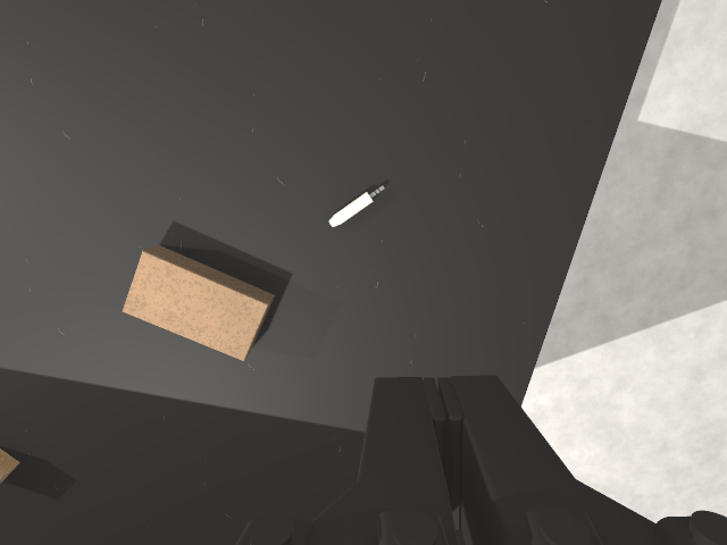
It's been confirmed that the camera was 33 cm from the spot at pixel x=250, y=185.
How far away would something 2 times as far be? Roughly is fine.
66 cm

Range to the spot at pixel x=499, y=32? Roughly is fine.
30 cm

